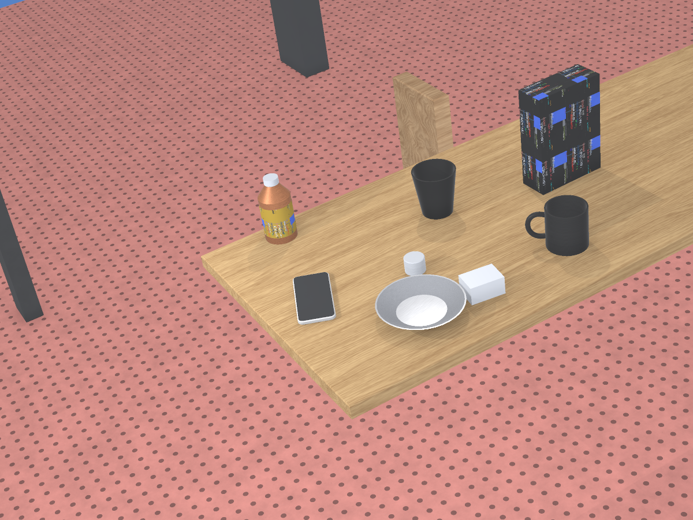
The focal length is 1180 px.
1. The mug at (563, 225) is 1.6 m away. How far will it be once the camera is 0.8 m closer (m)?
0.8
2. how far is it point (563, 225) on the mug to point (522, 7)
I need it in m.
2.6
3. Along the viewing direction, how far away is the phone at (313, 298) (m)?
1.6
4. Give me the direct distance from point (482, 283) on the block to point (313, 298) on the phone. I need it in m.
0.2
